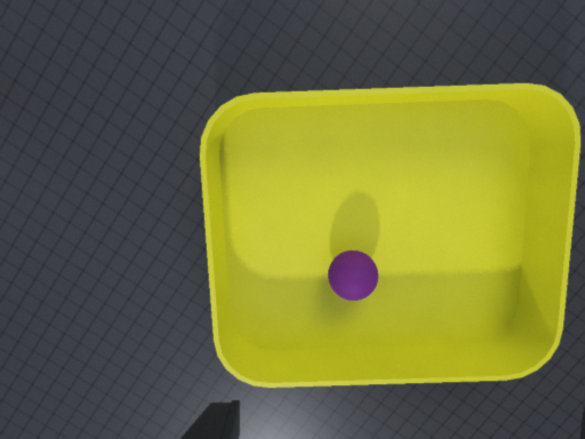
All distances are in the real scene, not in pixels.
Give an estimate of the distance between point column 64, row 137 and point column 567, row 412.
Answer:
0.337 metres.
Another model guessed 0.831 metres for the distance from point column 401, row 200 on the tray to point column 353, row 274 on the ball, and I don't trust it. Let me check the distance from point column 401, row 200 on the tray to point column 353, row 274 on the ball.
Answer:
0.052 metres.
